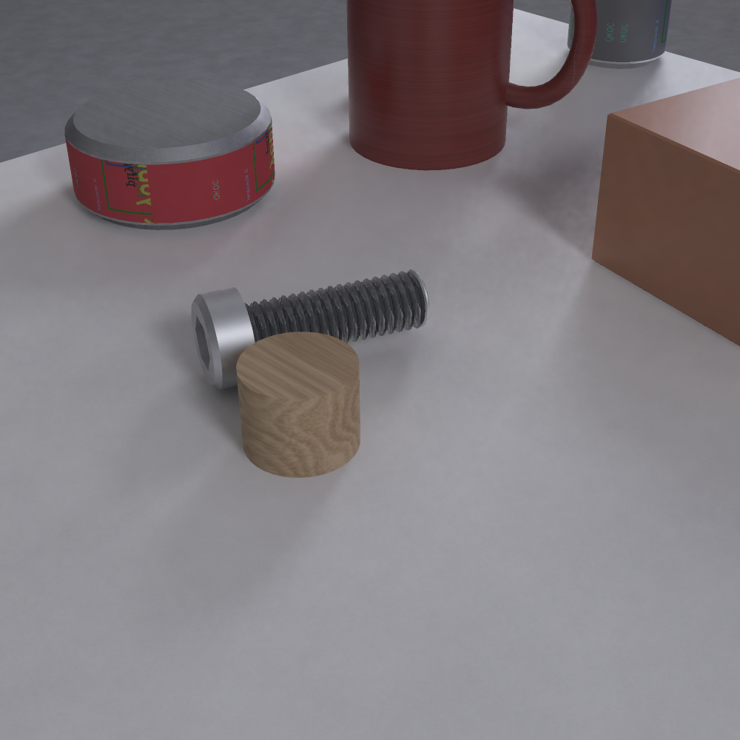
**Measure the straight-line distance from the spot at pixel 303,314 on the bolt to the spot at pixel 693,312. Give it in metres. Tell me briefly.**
0.138 meters or so.

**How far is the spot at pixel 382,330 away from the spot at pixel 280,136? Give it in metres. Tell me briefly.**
Estimated: 0.199 meters.

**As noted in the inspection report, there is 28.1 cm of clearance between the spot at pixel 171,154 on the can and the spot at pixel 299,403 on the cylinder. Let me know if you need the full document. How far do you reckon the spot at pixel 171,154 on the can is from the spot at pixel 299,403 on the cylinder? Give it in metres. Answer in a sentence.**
I get 0.281 meters.

